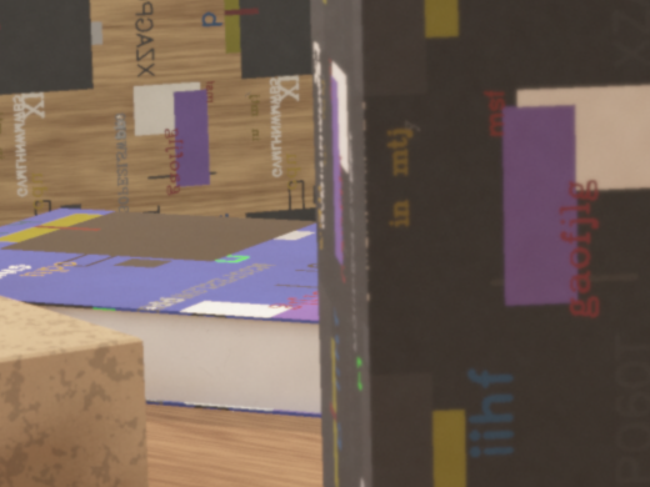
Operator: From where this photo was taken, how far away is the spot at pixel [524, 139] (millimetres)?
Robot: The depth is 539 mm.
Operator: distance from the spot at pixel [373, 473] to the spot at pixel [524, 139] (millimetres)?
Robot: 62 mm
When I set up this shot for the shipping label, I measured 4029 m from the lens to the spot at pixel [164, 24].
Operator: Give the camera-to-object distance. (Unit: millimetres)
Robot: About 4029 mm, going by the photo. Is 4029 m a typo?
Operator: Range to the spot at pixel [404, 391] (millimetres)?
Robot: That's 544 mm.
